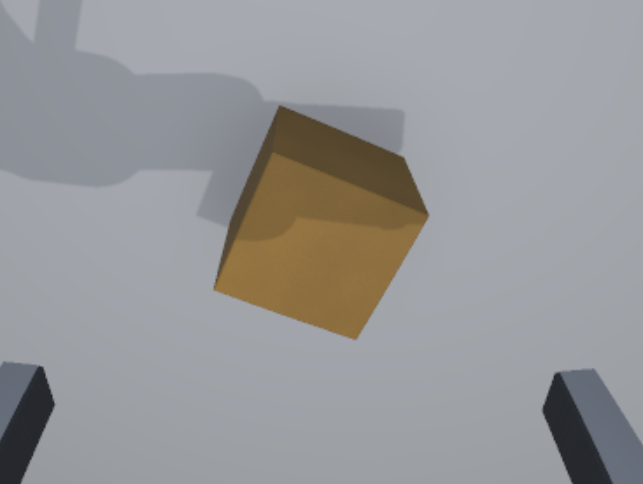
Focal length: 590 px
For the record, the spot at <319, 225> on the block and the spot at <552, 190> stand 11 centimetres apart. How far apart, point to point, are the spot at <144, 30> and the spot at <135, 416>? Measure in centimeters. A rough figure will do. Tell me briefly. 19 centimetres
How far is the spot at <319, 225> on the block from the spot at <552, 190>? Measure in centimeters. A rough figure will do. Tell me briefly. 11 centimetres
